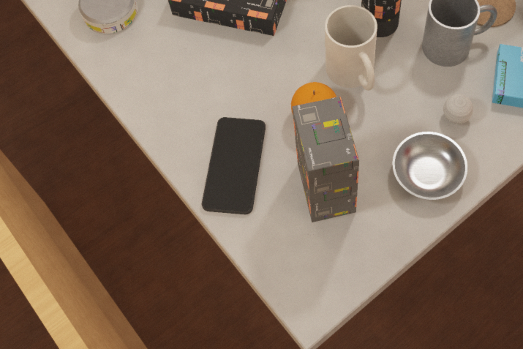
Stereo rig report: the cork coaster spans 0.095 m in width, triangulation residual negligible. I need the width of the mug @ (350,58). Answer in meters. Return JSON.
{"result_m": 0.069}
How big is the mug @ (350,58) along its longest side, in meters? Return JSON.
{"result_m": 0.123}
